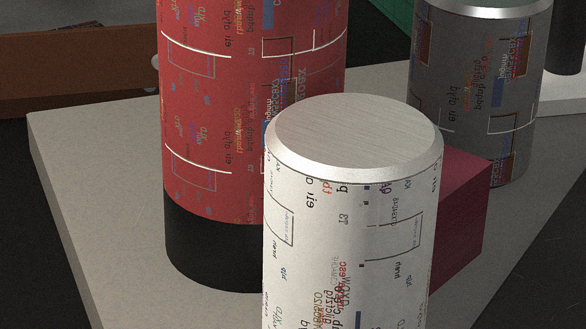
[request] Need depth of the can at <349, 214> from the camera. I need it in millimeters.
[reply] 446 millimeters
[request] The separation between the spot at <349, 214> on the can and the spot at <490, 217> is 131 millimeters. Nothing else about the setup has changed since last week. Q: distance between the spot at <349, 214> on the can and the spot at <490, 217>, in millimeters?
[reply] 131 millimeters
